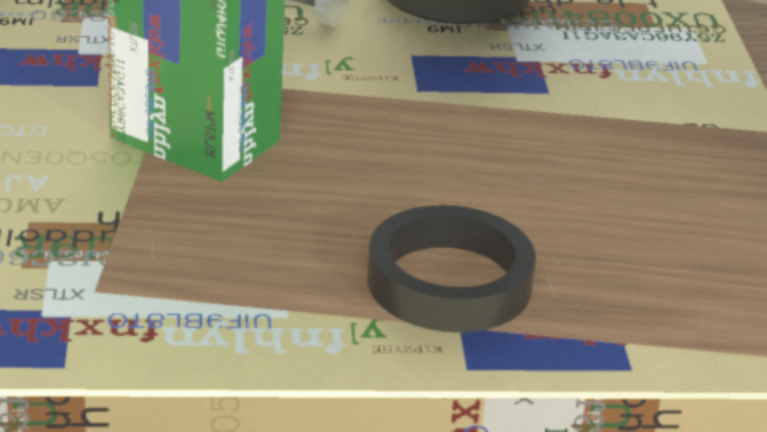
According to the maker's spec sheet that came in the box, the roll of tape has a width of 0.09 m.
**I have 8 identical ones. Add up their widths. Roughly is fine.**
0.72 m

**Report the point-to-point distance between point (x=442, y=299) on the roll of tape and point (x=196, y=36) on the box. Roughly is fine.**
Around 0.22 m

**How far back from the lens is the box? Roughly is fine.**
Around 1.1 m

